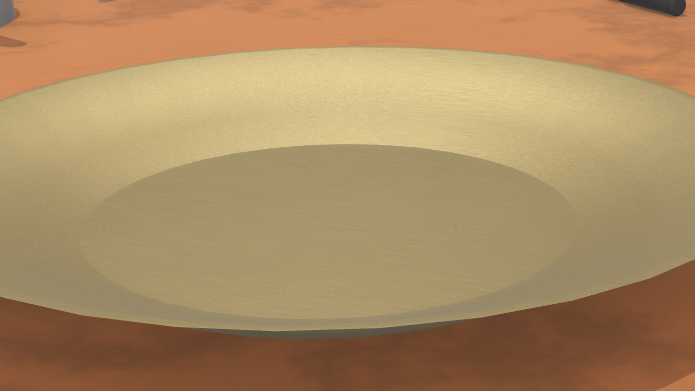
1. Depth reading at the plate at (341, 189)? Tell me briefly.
Depth: 0.452 meters.
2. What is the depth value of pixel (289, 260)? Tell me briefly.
I'd say 0.398 meters.
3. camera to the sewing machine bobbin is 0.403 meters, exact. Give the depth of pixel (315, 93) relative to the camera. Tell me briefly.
Close to 0.518 meters.
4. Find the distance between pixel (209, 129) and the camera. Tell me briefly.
0.499 meters or so.
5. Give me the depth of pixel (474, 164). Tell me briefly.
It's roughly 0.472 meters from the lens.
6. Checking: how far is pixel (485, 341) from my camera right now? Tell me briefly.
Around 0.357 meters.
